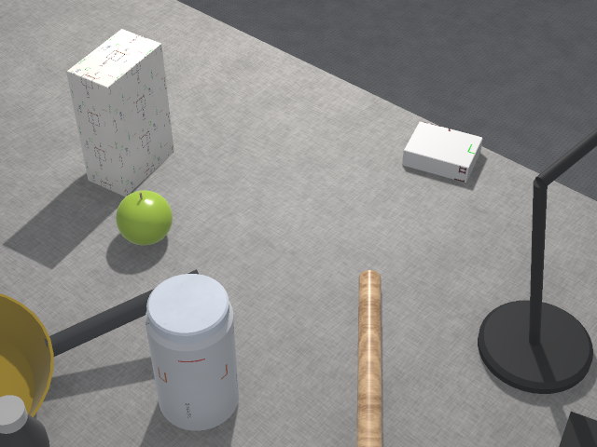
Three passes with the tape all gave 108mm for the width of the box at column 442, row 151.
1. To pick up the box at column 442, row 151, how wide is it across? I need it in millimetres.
108
